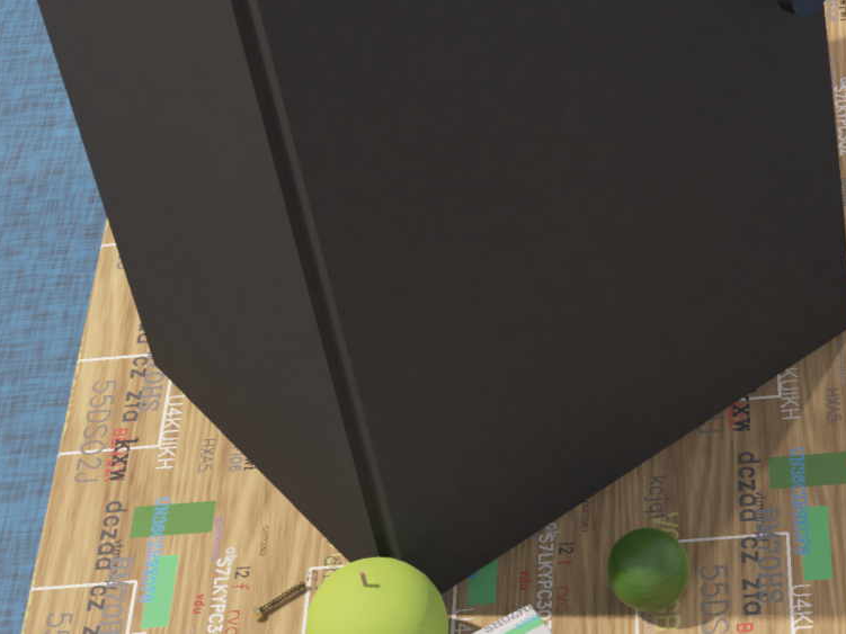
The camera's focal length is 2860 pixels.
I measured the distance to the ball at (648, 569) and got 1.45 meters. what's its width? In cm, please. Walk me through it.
Depth = 145.0 cm (as stated)
Edges: (606, 569), (688, 569)
Size in pixels = 688 - 606 = 82 px
Physical size = depth × size in pixels / focal length = 145.0 × 82 / 2860 = 4.2 cm
